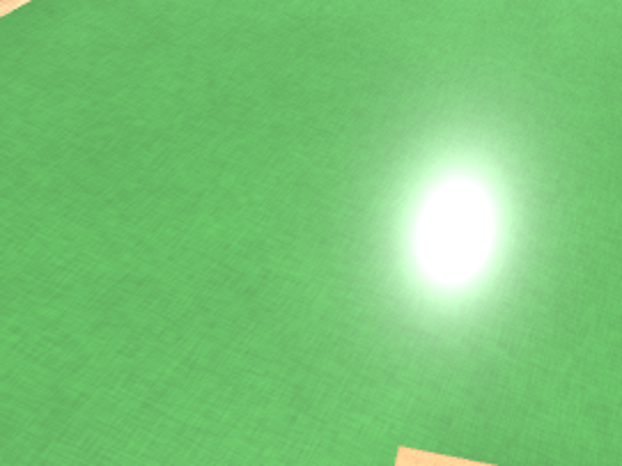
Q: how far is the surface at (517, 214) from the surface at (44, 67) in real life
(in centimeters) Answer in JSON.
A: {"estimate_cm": 35.3}
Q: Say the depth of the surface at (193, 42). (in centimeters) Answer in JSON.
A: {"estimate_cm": 49.4}
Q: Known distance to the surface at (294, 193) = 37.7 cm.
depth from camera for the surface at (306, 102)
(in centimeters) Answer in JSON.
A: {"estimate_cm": 44.1}
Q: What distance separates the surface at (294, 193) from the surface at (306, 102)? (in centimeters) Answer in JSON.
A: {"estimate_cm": 9.7}
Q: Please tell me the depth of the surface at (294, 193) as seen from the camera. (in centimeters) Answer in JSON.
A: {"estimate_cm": 37.7}
